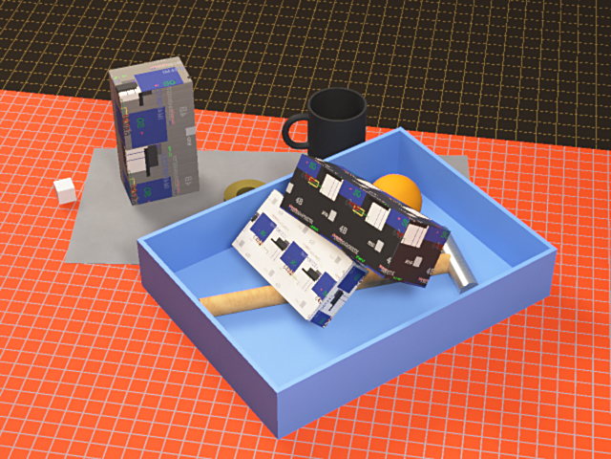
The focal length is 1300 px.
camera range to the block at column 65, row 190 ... 1.7 m
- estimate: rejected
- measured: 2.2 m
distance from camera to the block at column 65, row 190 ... 2.2 m
